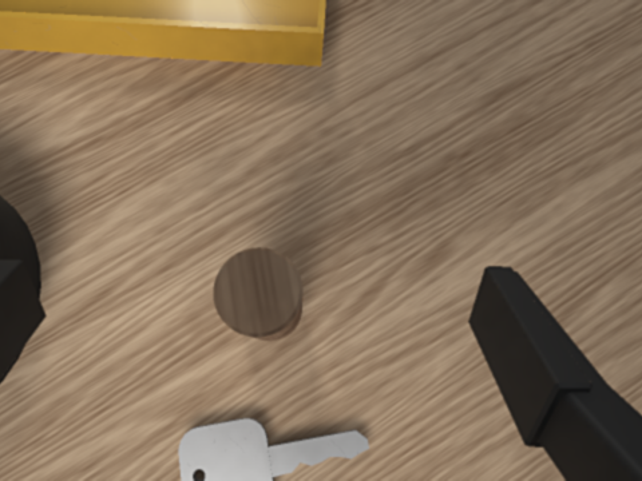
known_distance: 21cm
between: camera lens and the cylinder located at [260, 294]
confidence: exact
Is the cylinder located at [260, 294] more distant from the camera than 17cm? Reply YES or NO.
YES
